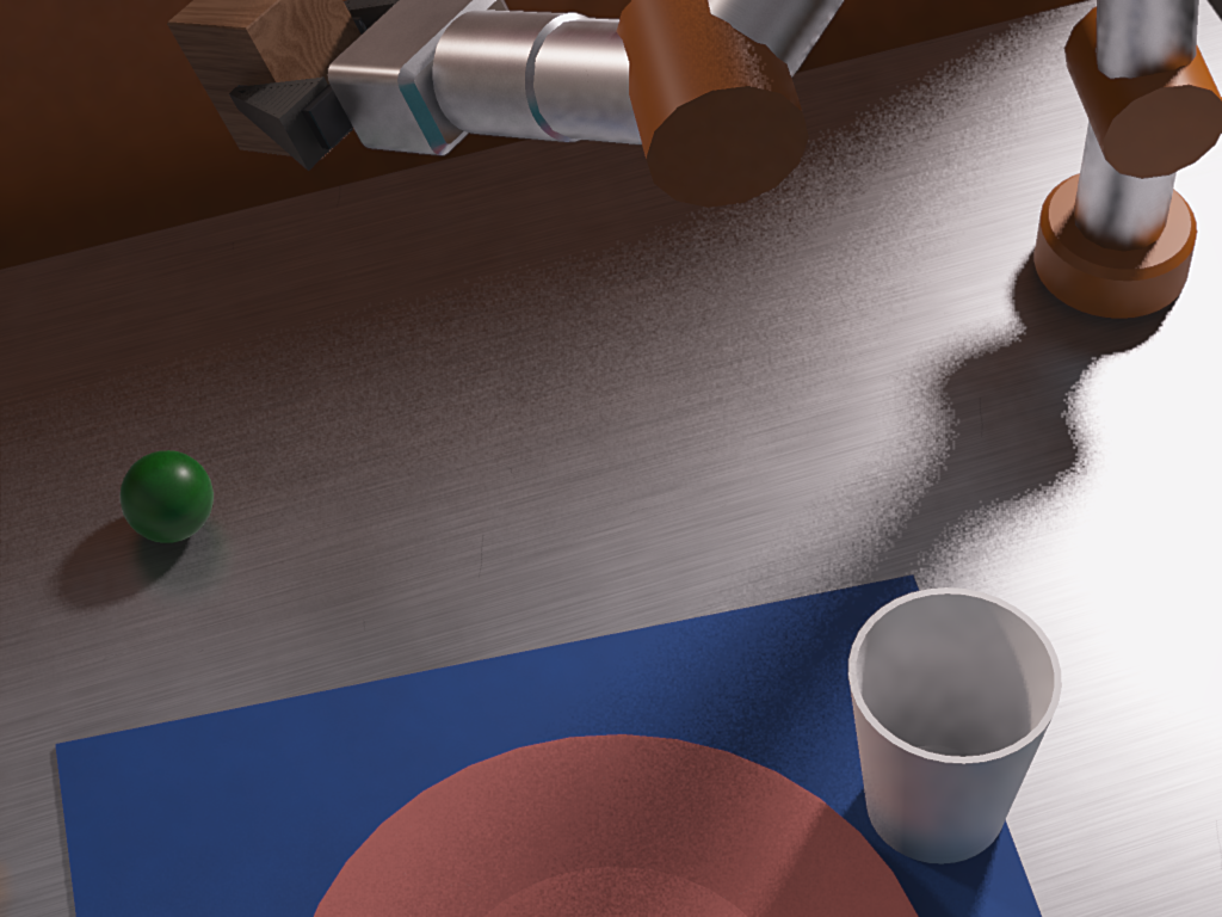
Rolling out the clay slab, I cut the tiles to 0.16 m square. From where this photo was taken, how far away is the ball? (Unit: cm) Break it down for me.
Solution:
Actual span ~ 4.2 cm
Edges: (126, 516), (208, 475)
Span in pixels = sqrt((208 - 126)**2 + (516 - 475)**2) = 92 px
Focal length ~ 2720 px
Distance from the camera = focal length * actual span / span in pixels = 2720 * 4.2 / 92 = 124.2 cm
